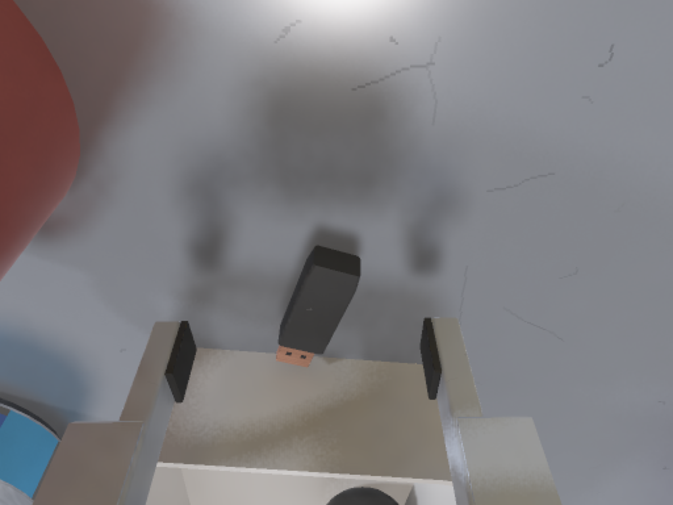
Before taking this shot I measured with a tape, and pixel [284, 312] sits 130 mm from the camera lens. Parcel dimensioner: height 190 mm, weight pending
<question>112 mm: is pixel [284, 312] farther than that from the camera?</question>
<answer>Yes.</answer>
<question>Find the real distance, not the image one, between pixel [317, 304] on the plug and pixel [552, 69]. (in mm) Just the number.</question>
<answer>68</answer>
